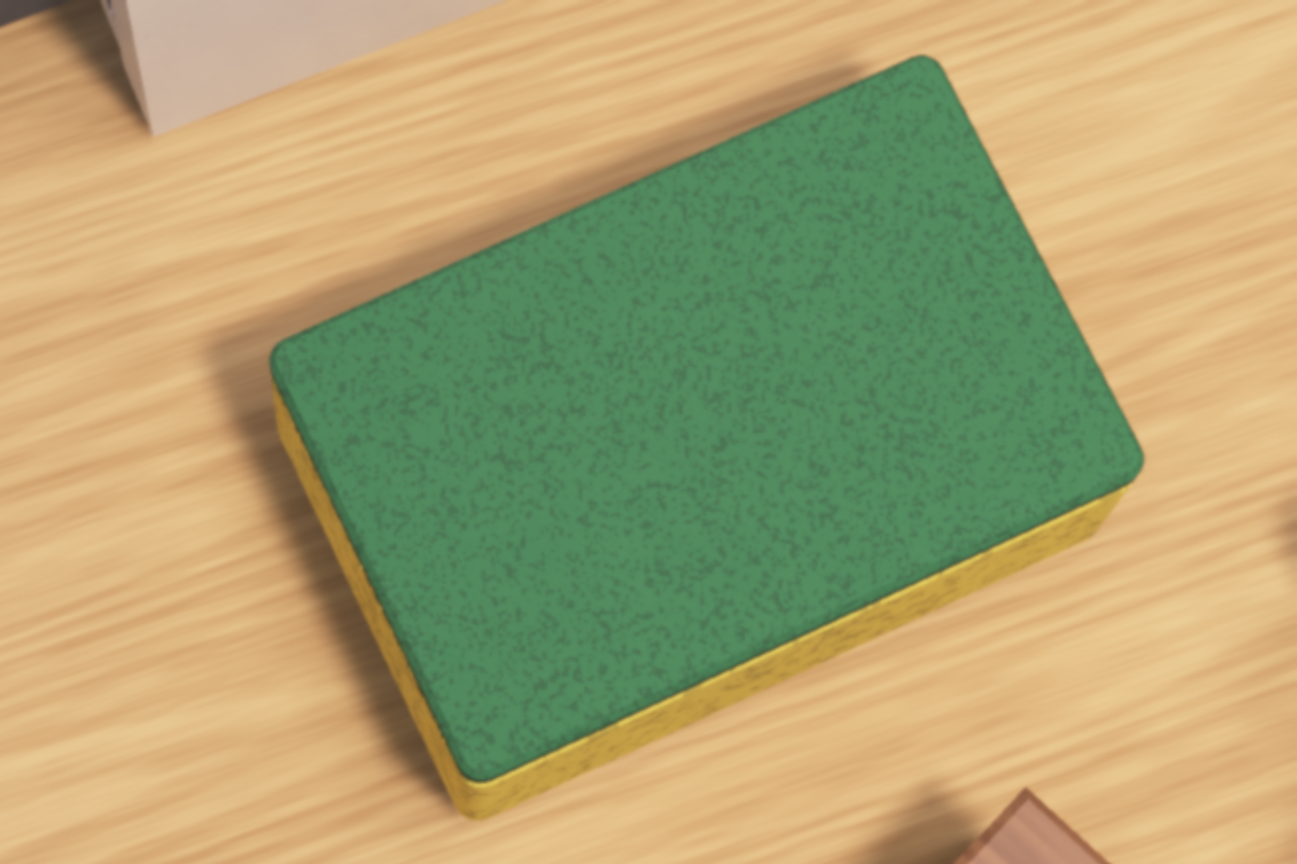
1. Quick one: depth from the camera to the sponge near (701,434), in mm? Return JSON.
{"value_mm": 560}
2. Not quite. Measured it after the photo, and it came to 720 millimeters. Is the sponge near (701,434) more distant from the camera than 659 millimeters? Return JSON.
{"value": true}
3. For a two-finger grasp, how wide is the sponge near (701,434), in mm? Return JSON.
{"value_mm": 94}
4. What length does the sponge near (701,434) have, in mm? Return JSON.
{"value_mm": 136}
